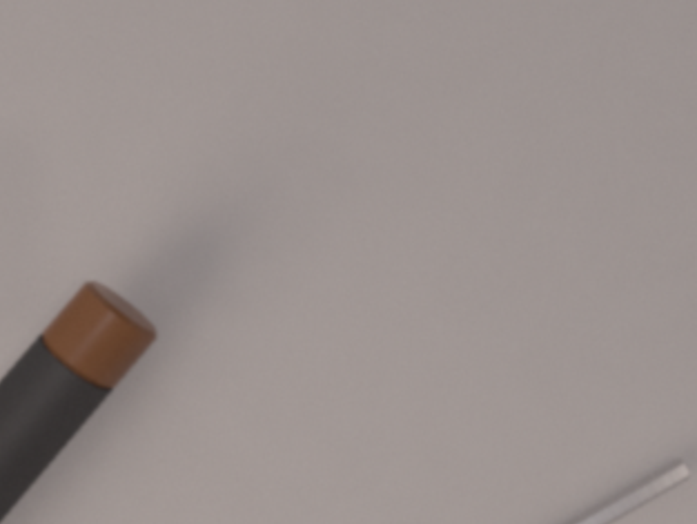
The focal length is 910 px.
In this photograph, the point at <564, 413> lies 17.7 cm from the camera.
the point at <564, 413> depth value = 17.7 cm
